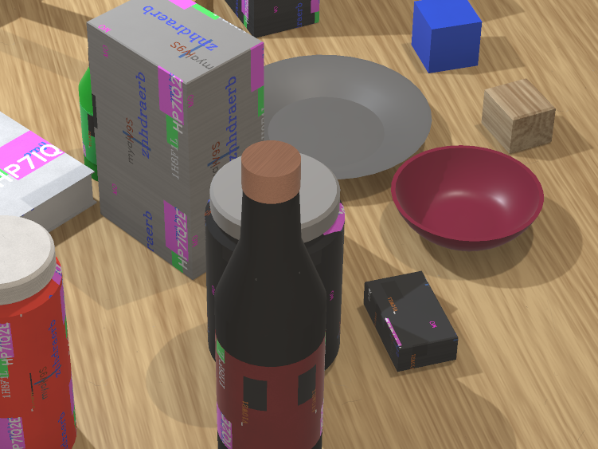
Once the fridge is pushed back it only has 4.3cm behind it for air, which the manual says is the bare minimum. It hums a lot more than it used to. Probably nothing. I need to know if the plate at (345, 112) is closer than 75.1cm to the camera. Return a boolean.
False
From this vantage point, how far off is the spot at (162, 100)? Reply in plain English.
About 106.7cm from the camera.
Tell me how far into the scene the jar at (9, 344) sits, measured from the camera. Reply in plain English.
Close to 93.5cm.
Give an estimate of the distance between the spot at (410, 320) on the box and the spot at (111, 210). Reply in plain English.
Just about 22.9cm.
